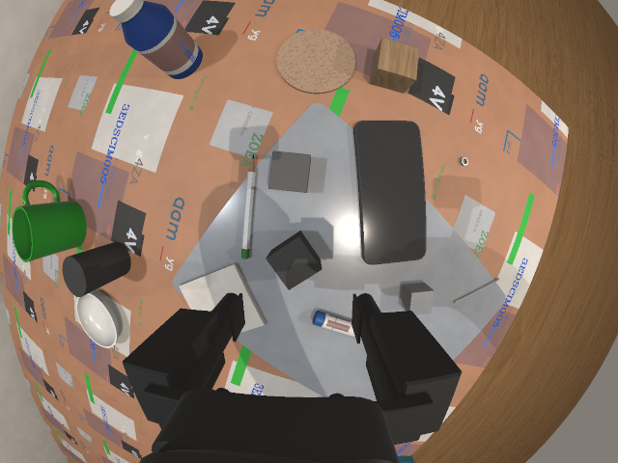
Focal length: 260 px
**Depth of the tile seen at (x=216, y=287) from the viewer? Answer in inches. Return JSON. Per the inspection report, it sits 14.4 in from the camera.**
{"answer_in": 14.4}

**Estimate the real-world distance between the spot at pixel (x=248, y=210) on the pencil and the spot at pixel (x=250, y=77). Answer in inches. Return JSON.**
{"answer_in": 8}

